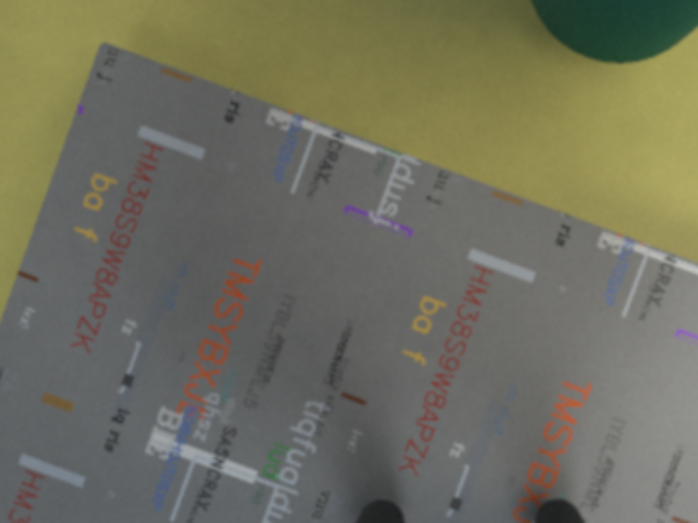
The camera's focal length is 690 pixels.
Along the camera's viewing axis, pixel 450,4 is 204 mm out.
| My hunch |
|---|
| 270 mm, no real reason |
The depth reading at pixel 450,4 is 204 mm.
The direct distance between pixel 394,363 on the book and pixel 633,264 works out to 63 mm.
